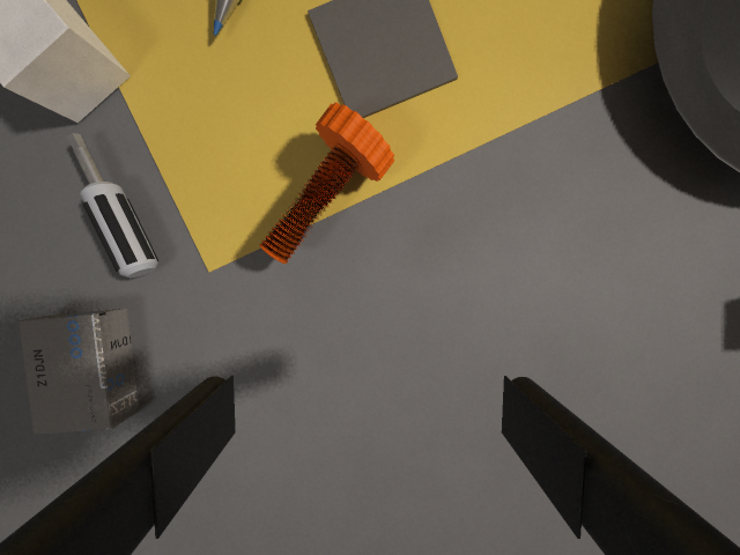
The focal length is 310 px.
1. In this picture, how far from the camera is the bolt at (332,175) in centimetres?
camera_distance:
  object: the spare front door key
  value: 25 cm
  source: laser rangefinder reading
Roughly 17.6 cm.
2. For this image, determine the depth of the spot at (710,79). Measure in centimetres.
It's 19.9 cm away.
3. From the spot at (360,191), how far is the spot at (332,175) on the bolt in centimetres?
Somewhere around 3.5 cm.
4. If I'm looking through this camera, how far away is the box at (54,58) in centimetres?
Close to 16.8 cm.
